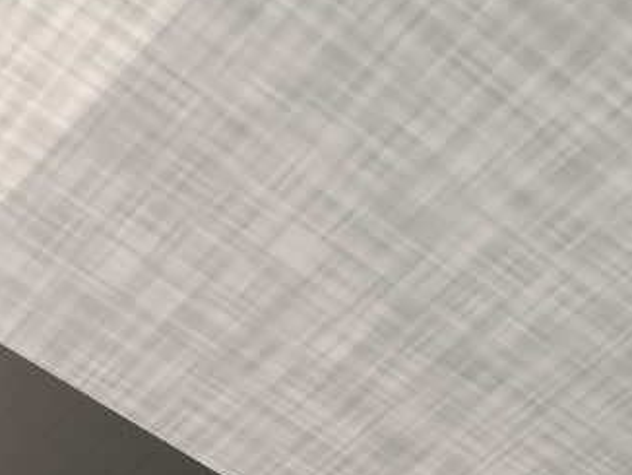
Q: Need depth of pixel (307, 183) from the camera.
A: Roughly 9.1 inches.
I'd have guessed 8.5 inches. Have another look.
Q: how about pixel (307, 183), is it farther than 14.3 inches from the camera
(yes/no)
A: No.
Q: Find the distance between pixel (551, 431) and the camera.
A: Roughly 10.6 inches.
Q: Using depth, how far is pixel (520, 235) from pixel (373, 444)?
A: Roughly 2.5 inches.
